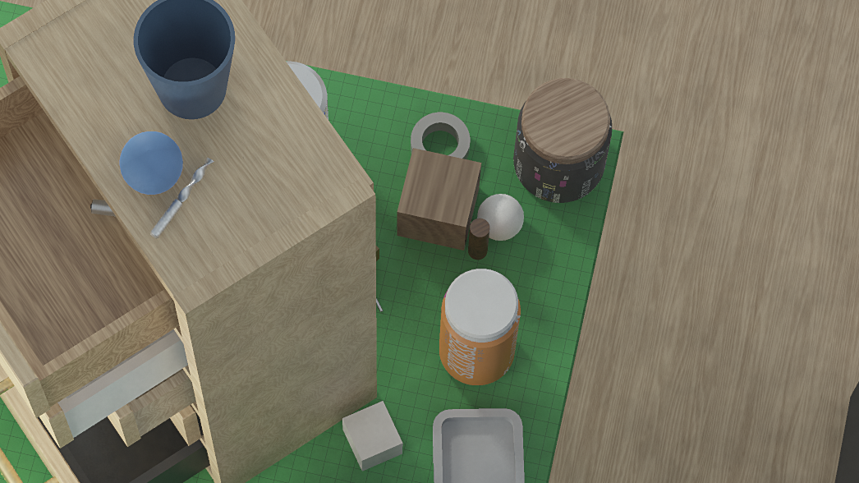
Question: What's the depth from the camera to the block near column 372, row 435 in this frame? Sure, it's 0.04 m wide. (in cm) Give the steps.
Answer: Actual size = 4.0 cm (as stated)
Edges: (351, 445), (394, 426)
Size in the image = sqrt((394 - 351)^2 + (445 - 426)^2) = 47 px
Focal length: about 2820 px
Distance = focal length * actual size / size in the image = 2820 * 4.0 / 47 = 240.0 cm
